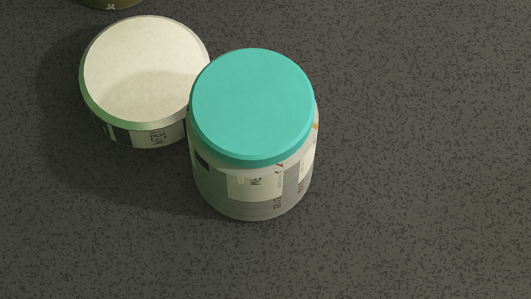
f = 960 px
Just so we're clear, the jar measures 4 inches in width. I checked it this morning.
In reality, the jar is 4 inches wide.
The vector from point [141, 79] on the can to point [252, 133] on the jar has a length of 6 inches.
